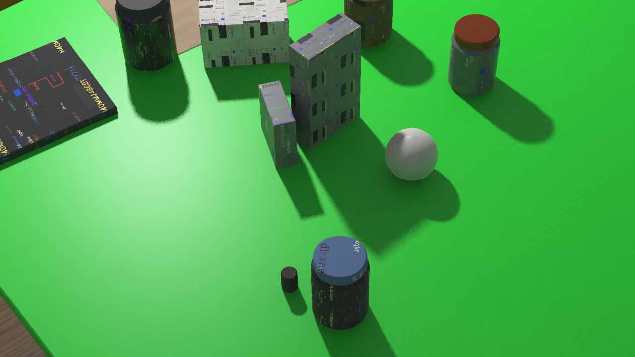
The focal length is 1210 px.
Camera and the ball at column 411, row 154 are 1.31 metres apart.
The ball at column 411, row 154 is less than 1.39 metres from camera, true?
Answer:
Yes
